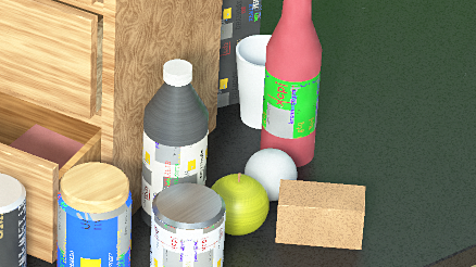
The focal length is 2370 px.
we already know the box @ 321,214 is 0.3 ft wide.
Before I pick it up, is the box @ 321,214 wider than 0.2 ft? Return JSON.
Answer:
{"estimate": true}
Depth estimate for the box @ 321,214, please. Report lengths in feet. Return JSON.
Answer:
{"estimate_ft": 8.3}
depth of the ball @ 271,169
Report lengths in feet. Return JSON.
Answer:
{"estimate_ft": 8.5}
